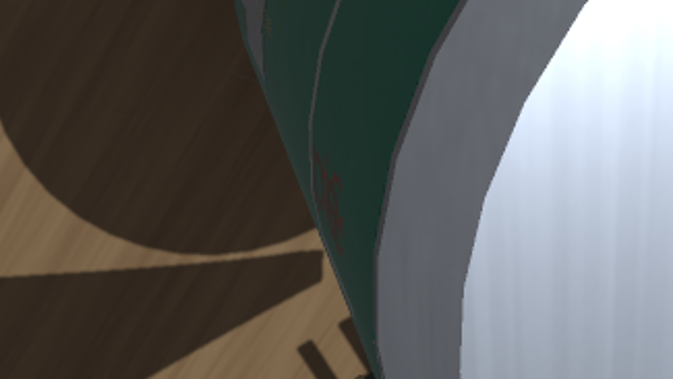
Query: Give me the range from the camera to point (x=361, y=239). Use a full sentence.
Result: The distance from the camera to point (x=361, y=239) is 54 mm.
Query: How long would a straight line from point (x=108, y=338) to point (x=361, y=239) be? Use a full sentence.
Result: Measured in 3D, the distance from point (x=108, y=338) to point (x=361, y=239) is 130 mm.
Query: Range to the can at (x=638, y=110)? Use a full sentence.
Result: The z-distance from the camera to the can at (x=638, y=110) is 44 mm.
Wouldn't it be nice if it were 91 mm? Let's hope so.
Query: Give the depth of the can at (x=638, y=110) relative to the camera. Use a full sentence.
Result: The camera is separated from the can at (x=638, y=110) by 44 mm.
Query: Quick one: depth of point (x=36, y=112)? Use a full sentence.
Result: Relative to the camera, point (x=36, y=112) sits at a depth of 147 mm.
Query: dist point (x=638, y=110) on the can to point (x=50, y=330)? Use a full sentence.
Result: The 3D distance between point (x=638, y=110) on the can and point (x=50, y=330) comes to 148 mm.
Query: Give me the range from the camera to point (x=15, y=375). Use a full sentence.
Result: In camera coordinates, point (x=15, y=375) has a depth of 170 mm.
